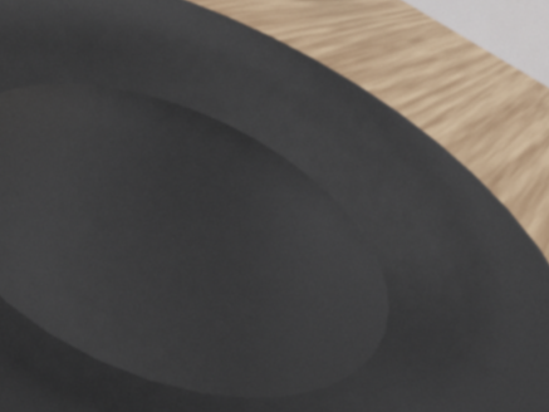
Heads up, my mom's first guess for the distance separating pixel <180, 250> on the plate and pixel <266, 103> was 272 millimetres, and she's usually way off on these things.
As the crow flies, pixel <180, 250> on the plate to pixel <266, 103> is 100 millimetres.
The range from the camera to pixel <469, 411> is 176 millimetres.
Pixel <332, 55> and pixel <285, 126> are 132 millimetres apart.
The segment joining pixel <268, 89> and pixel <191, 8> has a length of 44 millimetres.
